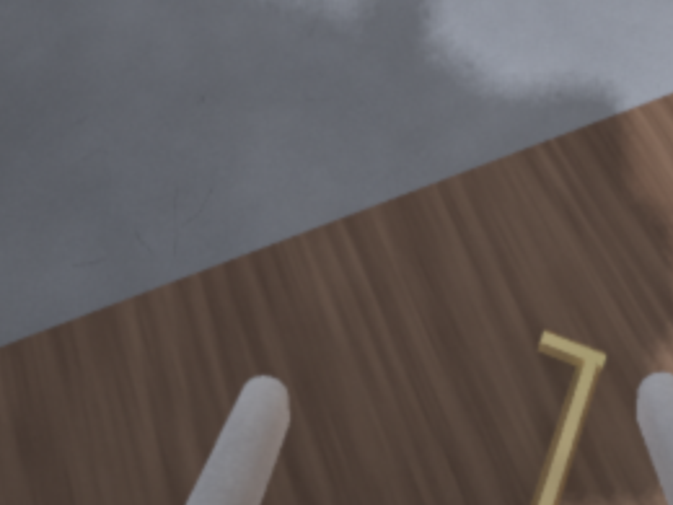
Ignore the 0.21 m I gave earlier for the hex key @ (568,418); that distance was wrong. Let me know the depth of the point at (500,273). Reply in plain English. It's about 0.18 m away.
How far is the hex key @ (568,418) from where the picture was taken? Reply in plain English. I'd say 0.162 m.
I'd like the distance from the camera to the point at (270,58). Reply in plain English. I'd estimate 0.21 m.
